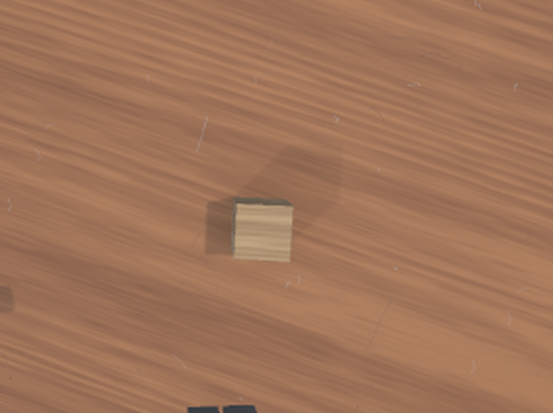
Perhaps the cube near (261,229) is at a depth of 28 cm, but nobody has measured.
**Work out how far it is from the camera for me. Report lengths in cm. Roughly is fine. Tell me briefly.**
34 cm or so.

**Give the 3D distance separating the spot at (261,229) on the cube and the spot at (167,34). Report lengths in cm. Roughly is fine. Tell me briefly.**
Around 13 cm, point to point.

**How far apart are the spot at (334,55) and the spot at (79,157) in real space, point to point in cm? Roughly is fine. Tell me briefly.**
About 16 cm.

